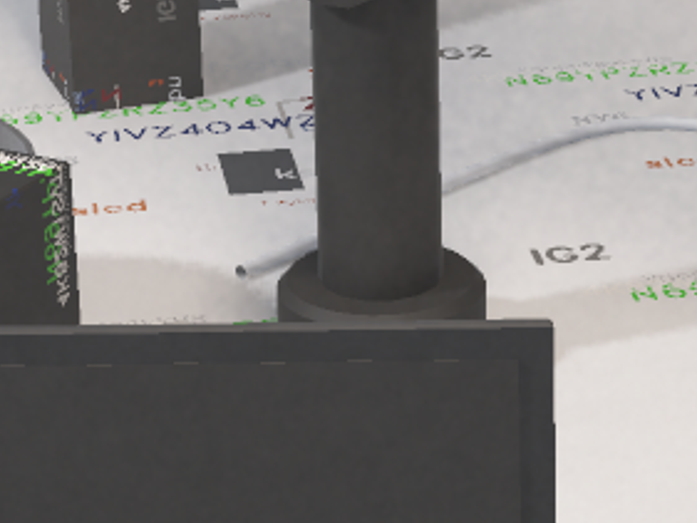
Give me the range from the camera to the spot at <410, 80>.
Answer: 1.122 m
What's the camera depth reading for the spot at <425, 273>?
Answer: 1.159 m
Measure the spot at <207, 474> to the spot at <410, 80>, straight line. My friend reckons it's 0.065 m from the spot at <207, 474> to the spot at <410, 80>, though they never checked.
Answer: 0.397 m
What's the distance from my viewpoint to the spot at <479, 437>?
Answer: 0.746 m
